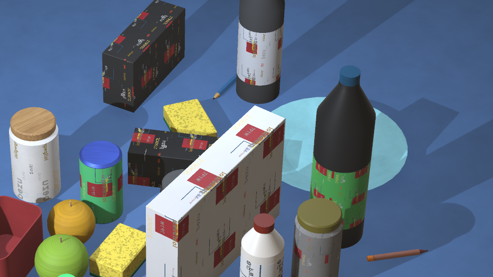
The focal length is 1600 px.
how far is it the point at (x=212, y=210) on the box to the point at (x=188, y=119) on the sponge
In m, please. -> approx. 0.39 m
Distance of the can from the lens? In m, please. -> approx. 2.44 m
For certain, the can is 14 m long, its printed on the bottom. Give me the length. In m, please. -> It looks closer to 0.13 m, so I'd double-check that 14 m.
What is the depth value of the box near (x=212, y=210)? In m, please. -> approx. 2.31 m
